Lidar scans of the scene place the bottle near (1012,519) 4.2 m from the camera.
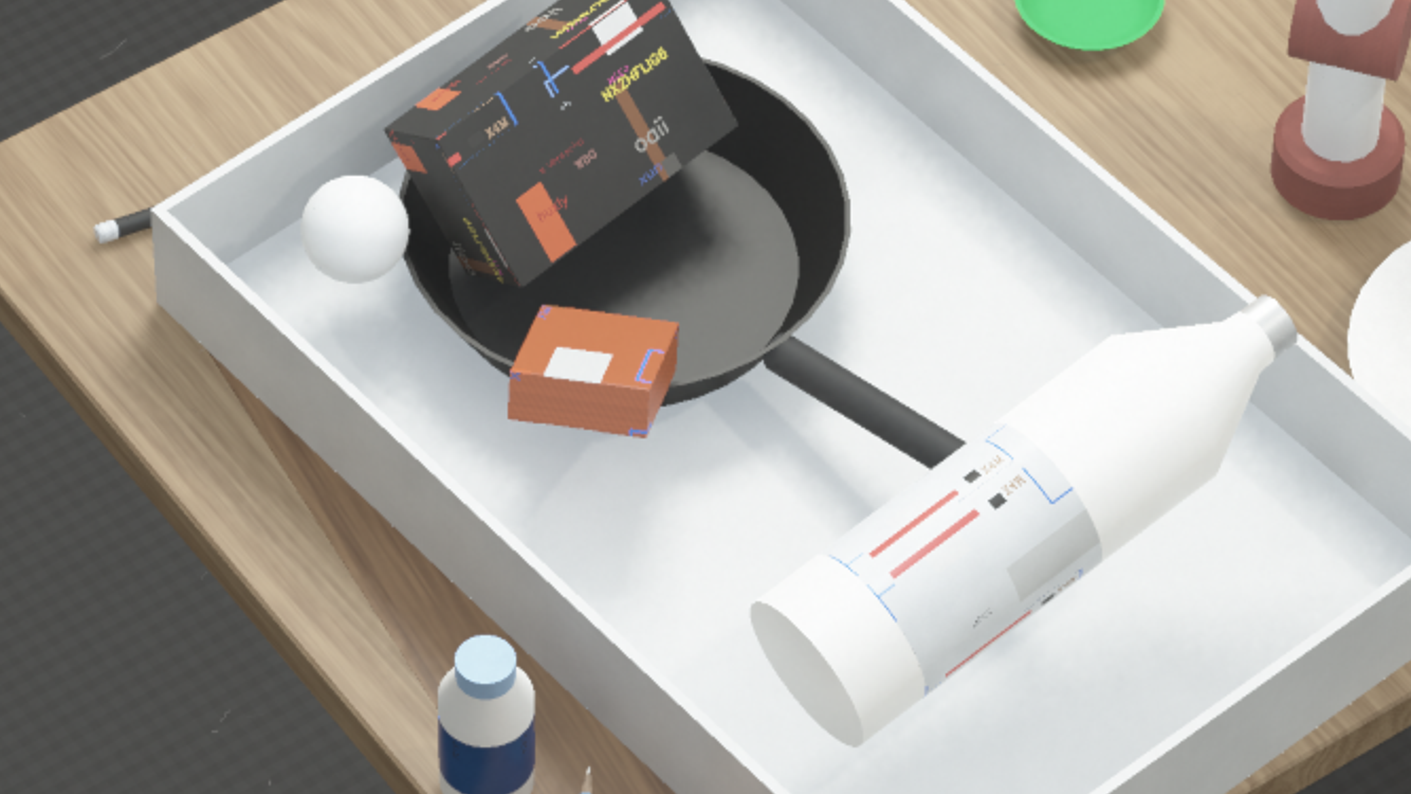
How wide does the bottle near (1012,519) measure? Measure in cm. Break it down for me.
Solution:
Distance = 420.0 cm (as stated)
Edges: (983, 429), (1089, 570)
Apparent size = sqrt((1089 - 983)^2 + (570 - 429)^2) = 176 px
Focal length ≈ 7440 px
Actual size = distance * apparent size / focal length = 420.0 * 176 / 7440 = 9.9 cm
